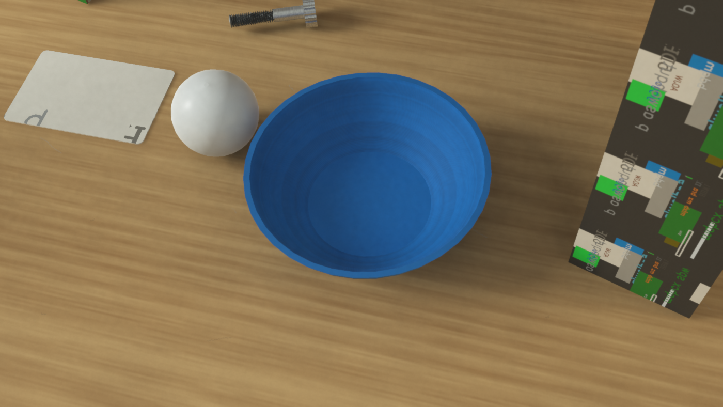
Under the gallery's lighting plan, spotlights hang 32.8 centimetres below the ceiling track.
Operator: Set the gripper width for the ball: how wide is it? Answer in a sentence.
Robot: Measured across, the ball comes to 4.4 centimetres.
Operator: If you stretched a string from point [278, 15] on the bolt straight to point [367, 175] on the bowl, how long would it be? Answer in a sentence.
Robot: A string stretched from point [278, 15] on the bolt to point [367, 175] on the bowl would measure 12.1 centimetres.
